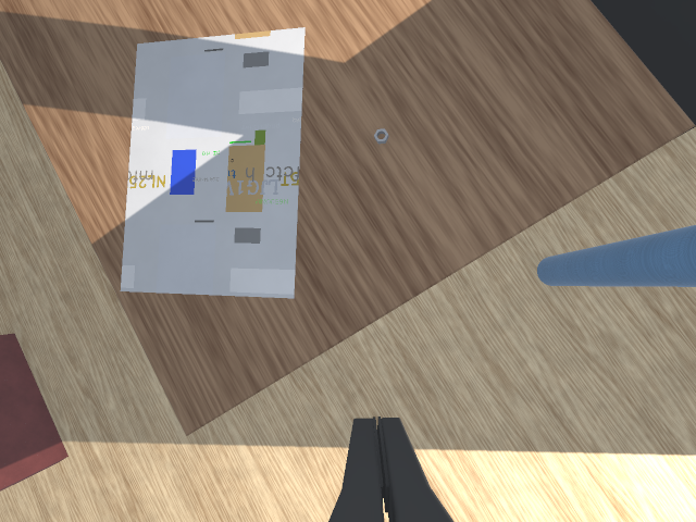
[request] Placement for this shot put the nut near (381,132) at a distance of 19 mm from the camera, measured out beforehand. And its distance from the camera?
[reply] Roughly 382 mm. The 19 mm figure must have the wrong number or unit.
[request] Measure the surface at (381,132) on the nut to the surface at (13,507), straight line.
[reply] It's about 1976 mm.
